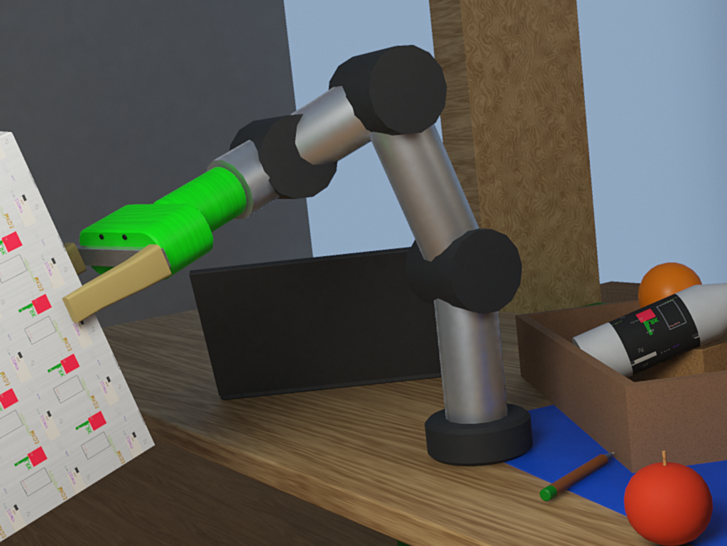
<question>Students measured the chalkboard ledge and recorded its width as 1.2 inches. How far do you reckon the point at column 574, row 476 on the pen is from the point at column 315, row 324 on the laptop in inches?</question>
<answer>18.7</answer>
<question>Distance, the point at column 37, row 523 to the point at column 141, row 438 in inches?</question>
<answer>114.8</answer>
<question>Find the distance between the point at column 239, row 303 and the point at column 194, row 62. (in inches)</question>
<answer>182.1</answer>
